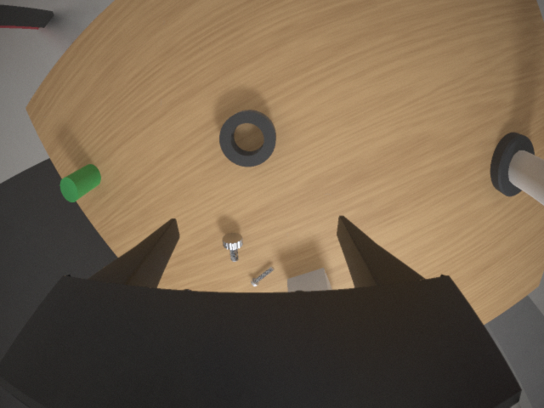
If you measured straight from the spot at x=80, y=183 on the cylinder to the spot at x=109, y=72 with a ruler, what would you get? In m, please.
0.131 metres
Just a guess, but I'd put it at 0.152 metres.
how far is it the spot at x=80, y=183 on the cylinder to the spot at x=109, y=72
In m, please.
0.131 metres
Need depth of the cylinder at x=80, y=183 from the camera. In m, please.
0.235 metres
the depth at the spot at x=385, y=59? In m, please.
0.209 metres
